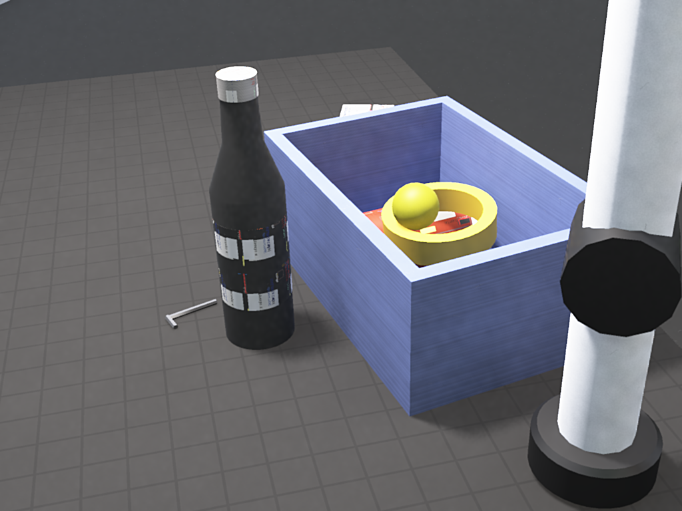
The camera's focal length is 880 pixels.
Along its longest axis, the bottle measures 23.5 cm.
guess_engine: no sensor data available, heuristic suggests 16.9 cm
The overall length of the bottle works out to 23.5 cm.
